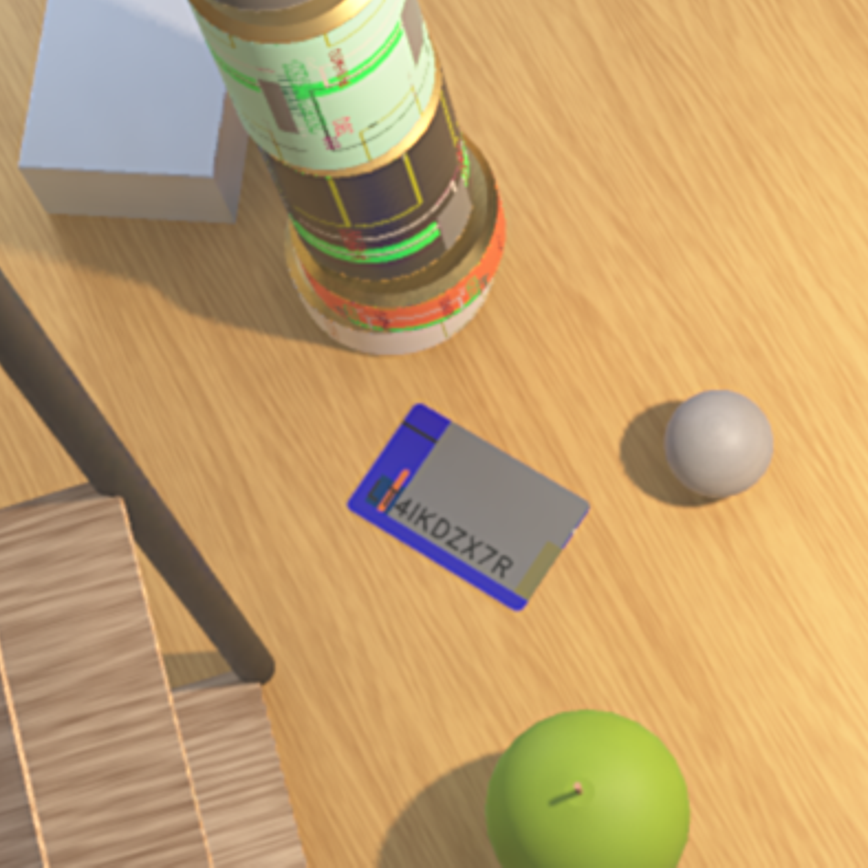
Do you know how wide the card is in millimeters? 53 millimetres
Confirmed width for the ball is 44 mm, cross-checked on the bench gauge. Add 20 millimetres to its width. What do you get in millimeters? 64 millimetres
